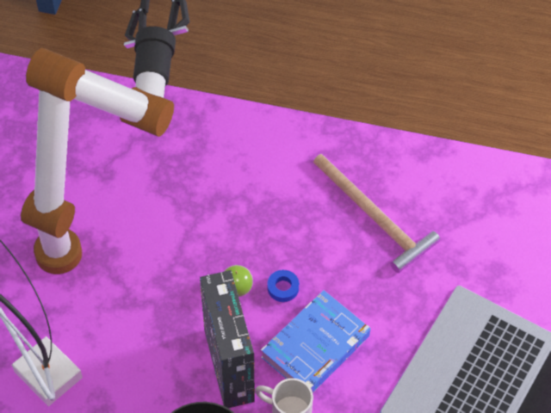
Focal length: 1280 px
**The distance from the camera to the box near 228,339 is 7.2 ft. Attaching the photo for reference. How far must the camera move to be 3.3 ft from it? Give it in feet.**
That comes to 3.9 ft.

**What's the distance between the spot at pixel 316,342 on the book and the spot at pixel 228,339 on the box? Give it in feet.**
Straight line: 0.8 ft.

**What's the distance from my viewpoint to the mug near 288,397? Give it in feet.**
It's 7.7 ft away.

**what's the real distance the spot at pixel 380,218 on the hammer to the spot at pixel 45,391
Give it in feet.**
Straight line: 2.4 ft.

